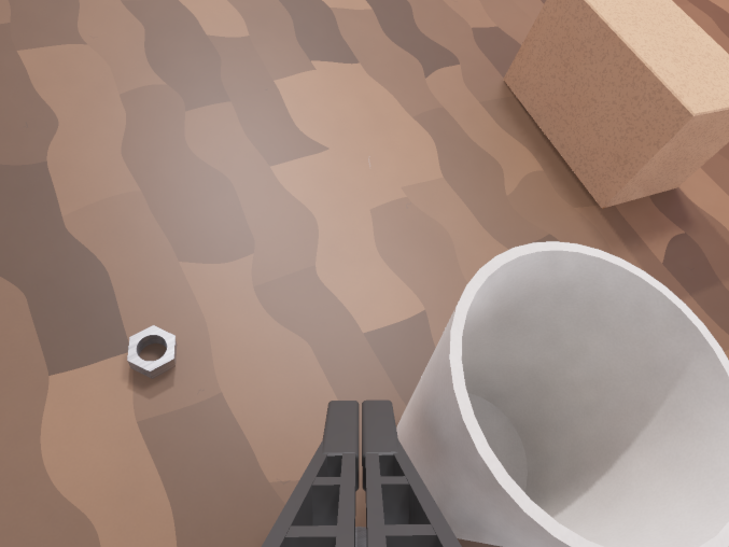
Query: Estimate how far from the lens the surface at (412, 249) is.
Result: ~25.5 centimetres
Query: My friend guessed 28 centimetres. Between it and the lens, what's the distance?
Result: ~25.5 centimetres
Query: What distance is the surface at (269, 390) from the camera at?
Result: ~20.2 centimetres
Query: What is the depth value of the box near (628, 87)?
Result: ~26.8 centimetres
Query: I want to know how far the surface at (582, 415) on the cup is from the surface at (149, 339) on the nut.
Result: ~16.4 centimetres
